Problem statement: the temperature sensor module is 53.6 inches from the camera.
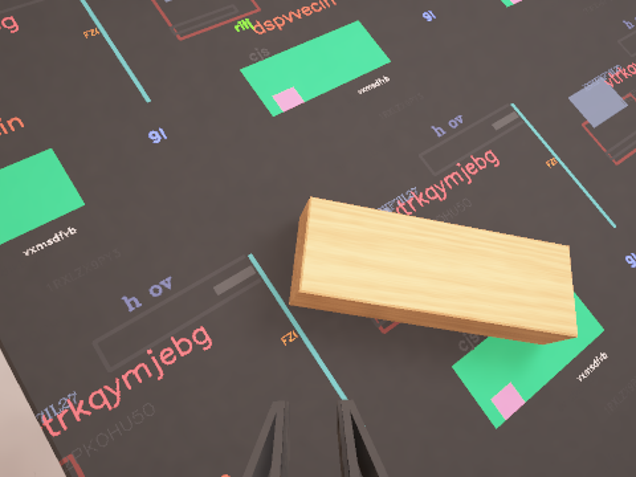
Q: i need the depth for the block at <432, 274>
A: 8.1 inches
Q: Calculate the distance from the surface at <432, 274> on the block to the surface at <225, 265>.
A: 3.5 inches
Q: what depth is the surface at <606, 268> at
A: 10.2 inches
